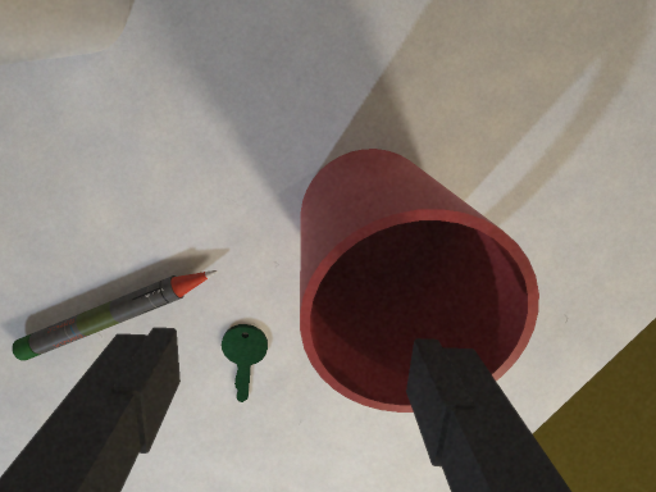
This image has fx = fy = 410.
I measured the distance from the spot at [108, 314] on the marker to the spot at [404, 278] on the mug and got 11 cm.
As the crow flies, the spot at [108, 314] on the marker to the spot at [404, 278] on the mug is 11 cm.
